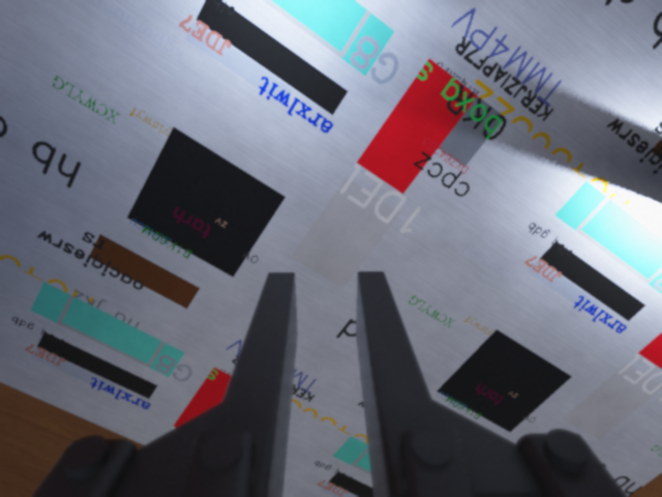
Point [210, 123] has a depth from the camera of 39cm.
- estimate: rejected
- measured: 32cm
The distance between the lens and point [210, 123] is 32cm.
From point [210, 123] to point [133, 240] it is 12cm.
